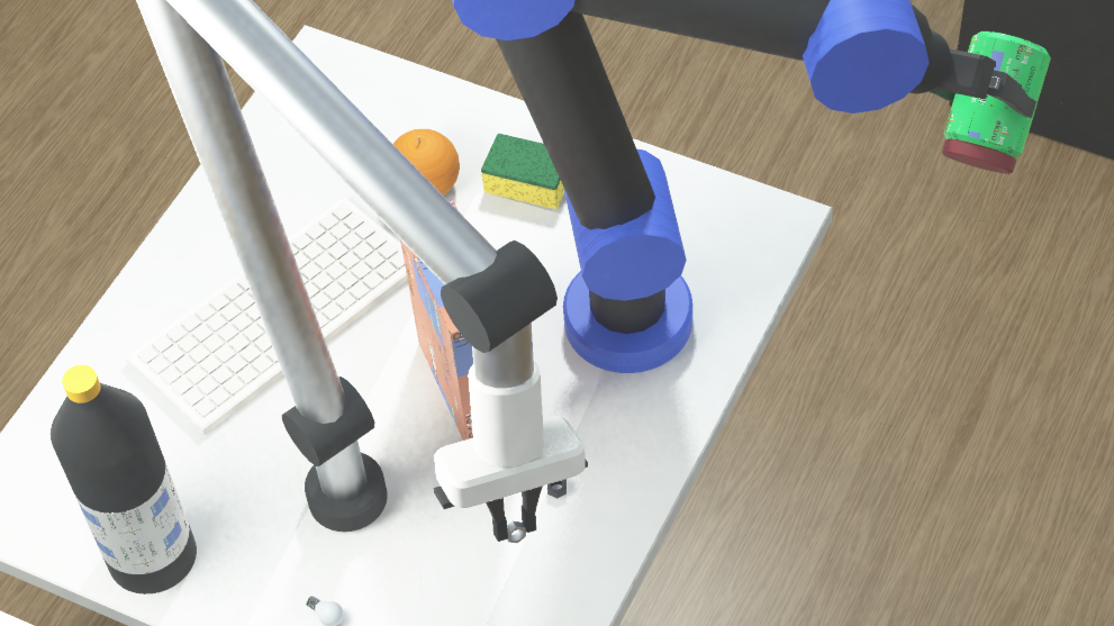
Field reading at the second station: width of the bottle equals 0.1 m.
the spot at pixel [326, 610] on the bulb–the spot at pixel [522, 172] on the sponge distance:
0.66 m
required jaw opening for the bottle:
0.1 m
